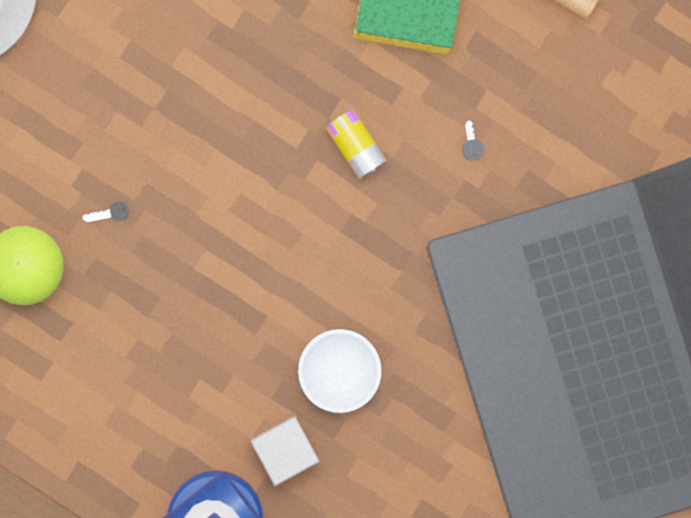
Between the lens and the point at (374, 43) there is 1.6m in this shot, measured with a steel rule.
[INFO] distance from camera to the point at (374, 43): 1.6m.
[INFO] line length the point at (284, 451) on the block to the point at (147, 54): 0.4m.
